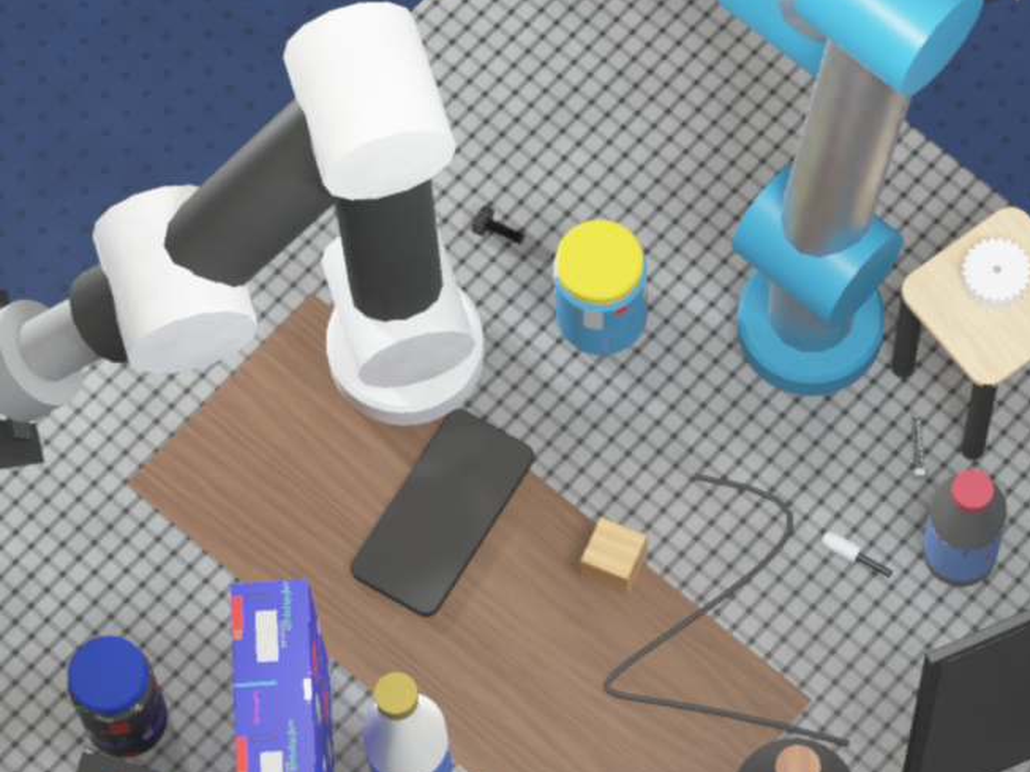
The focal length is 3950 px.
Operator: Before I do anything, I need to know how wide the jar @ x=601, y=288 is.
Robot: ~0.07 m
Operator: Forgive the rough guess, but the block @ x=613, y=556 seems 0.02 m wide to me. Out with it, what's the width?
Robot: ~0.04 m
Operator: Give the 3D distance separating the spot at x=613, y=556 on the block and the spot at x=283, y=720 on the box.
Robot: ~0.33 m
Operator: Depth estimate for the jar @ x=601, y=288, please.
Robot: ~3 m
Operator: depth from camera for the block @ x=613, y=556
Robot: ~3 m
